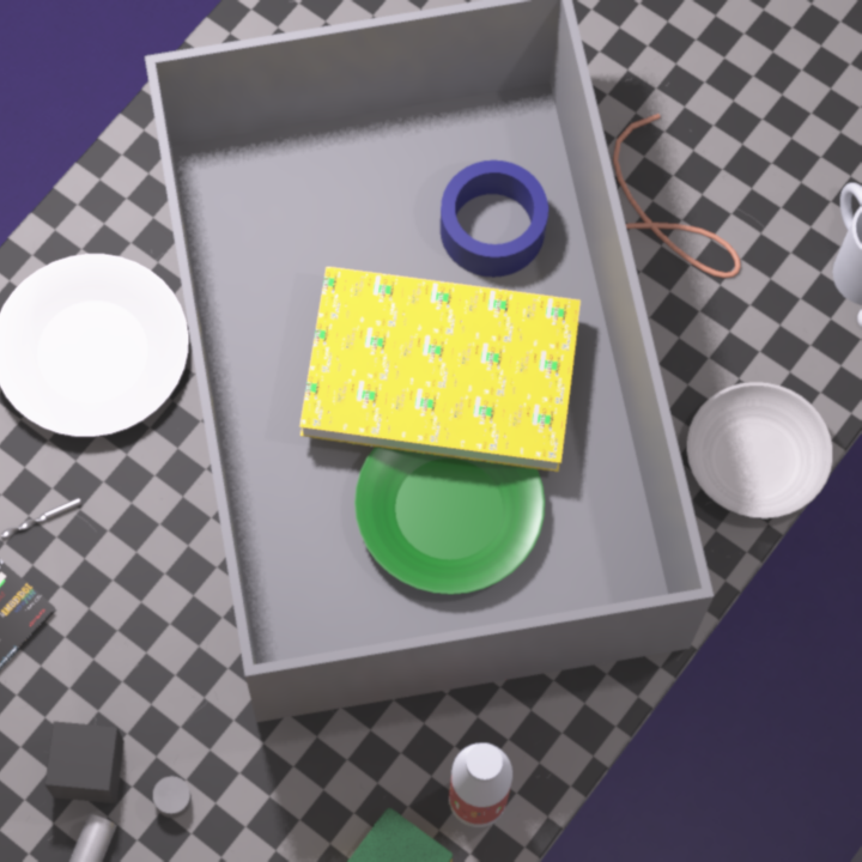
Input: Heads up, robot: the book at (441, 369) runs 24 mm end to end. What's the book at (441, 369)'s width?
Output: Probably around 17 centimetres.
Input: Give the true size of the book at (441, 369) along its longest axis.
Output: Roughly 24 centimetres. The 24 mm figure must have the wrong number or unit.
